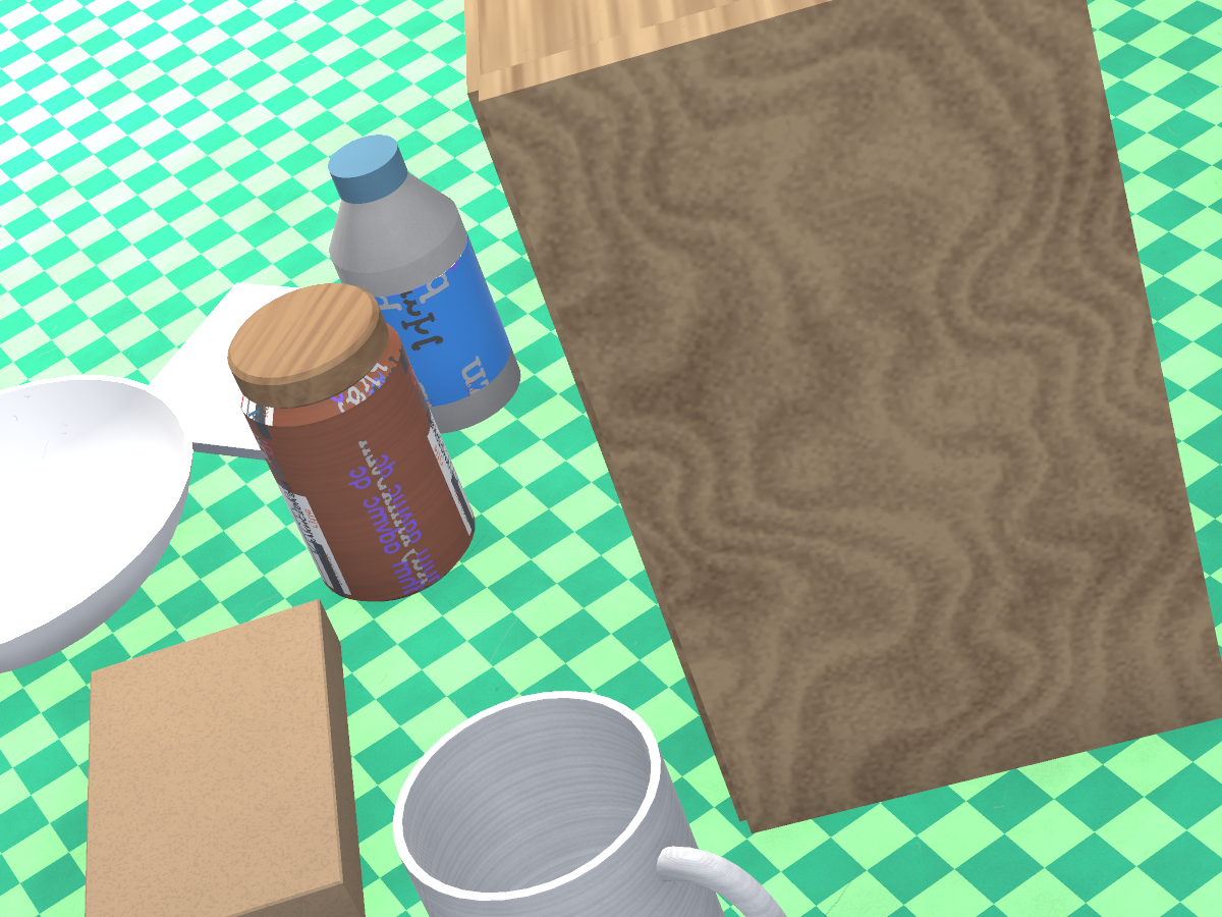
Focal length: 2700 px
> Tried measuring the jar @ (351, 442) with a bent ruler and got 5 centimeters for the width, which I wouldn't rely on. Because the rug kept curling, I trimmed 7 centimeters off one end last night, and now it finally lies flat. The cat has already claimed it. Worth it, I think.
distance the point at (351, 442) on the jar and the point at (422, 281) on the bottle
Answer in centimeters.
11
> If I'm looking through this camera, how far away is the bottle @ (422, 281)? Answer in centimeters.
110.5
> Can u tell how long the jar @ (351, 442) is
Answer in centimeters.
12.8
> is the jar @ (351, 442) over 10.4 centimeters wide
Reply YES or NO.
NO.
